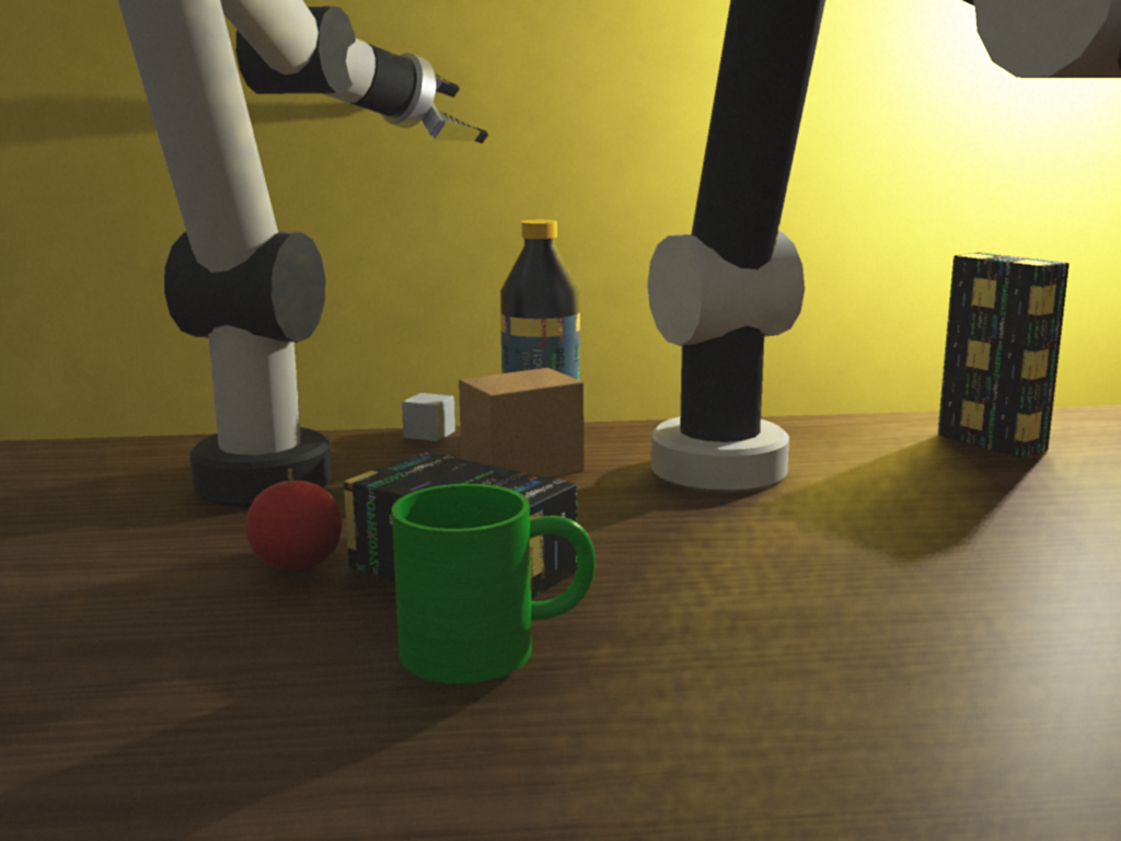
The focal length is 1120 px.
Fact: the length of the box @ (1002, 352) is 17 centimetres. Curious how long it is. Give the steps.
Physical size = 17.0 cm (from the question)
There's nothing to calculate: the length is 17.0 cm.
